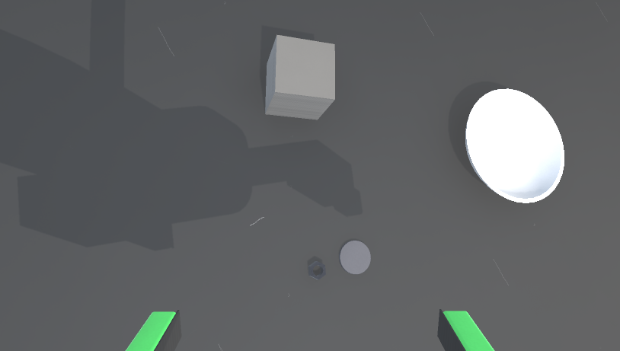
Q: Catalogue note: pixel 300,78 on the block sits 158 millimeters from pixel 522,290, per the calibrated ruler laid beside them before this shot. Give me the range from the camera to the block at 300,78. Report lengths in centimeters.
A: about 15.8 centimetres
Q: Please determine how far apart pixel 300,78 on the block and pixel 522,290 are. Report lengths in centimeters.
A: 15.8 centimetres
